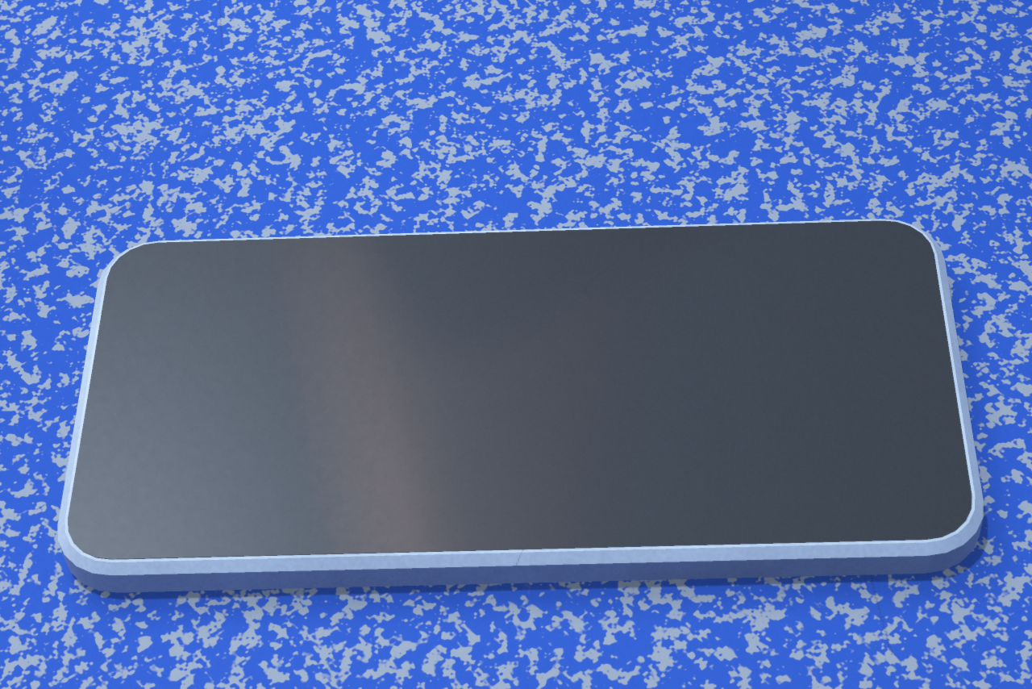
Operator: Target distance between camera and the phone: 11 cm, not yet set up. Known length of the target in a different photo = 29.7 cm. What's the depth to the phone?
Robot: 36.8 cm.
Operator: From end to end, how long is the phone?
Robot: 14.9 cm.
